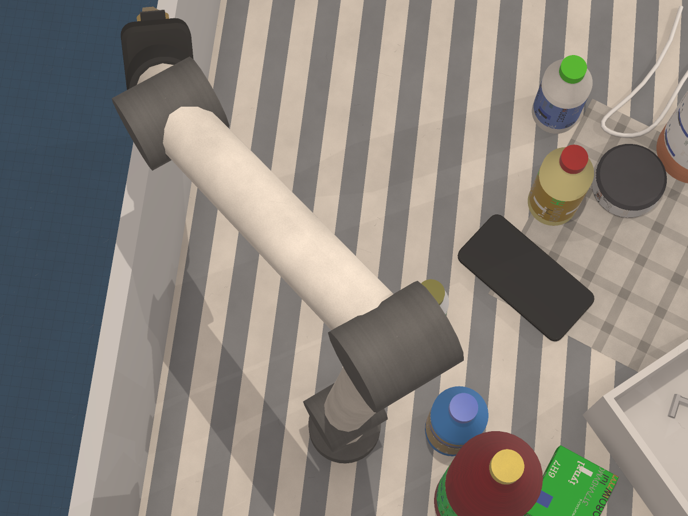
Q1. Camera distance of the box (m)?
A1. 1.454

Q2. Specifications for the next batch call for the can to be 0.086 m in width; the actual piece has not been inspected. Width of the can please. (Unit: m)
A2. 0.084

